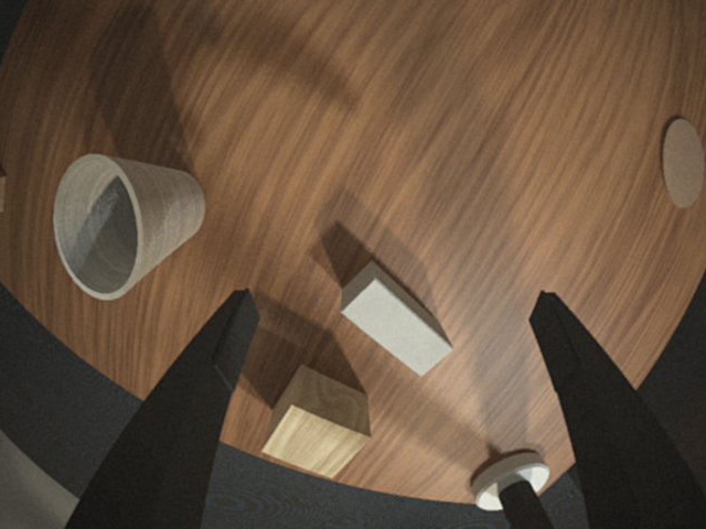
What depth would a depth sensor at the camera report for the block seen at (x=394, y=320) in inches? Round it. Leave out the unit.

7

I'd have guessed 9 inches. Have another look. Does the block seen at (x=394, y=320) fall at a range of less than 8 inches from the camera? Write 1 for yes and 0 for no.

1

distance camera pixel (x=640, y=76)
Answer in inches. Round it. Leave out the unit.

6

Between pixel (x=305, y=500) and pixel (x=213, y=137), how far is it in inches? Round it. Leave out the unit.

87

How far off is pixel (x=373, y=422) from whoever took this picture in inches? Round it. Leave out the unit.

9

